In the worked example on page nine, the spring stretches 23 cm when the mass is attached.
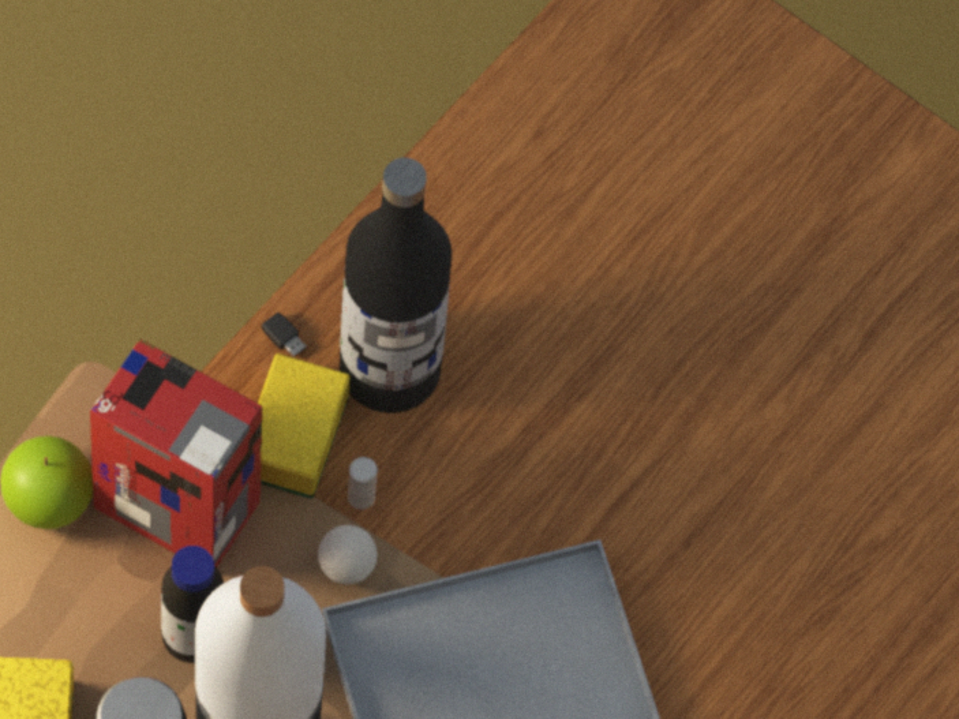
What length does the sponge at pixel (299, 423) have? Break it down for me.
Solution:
Depth ≈ 375.3 cm
Endpoints: (277, 487), (313, 364)
Size in pixels = √((313 − 277)² + (487 − 364)²) = 128 px
Focal length ≈ 5120 px
Real size = depth × size in pixels ÷ focal length = 375.3 × 128 ÷ 5120 = 9.4 cm
